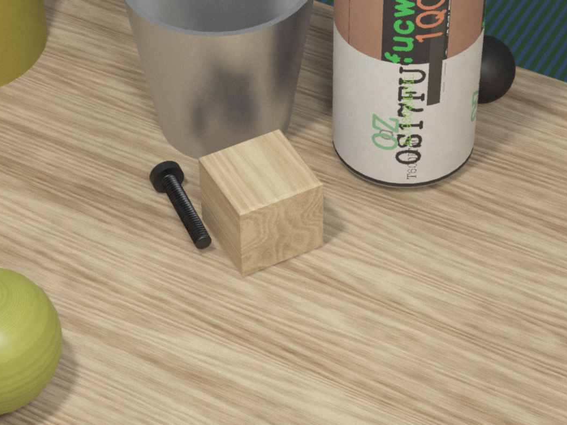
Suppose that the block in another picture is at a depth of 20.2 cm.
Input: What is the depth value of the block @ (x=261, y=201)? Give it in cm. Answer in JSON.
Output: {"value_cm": 74.6}
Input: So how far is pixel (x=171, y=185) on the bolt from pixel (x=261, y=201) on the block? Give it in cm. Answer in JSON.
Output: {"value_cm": 6.5}
